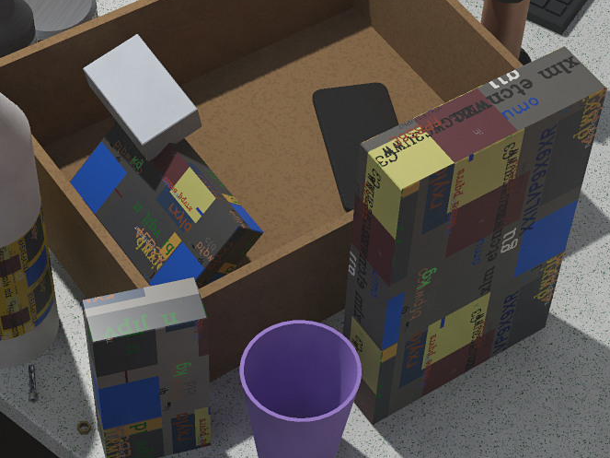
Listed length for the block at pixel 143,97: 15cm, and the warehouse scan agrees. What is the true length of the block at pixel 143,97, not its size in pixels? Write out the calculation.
Actual size = 15.0 cm, as given
So the length is 15.0 cm.
